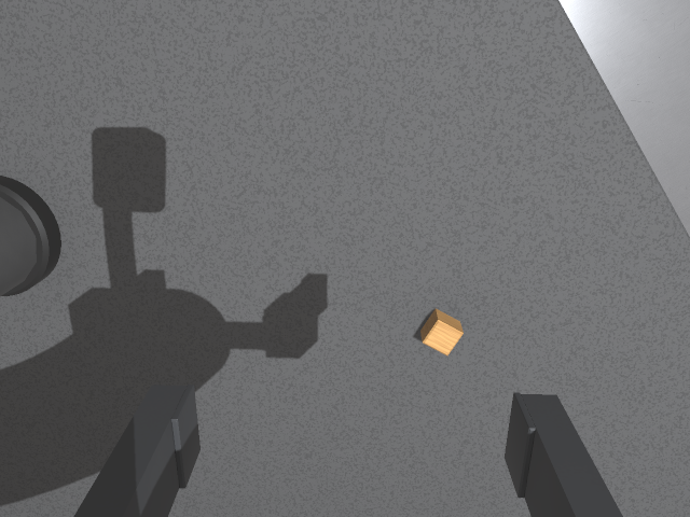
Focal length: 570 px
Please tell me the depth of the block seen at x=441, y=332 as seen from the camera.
~0.414 m
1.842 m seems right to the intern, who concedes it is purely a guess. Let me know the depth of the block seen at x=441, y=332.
~0.414 m
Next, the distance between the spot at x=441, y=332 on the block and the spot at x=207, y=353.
~0.187 m
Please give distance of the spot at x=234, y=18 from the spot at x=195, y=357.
~0.256 m
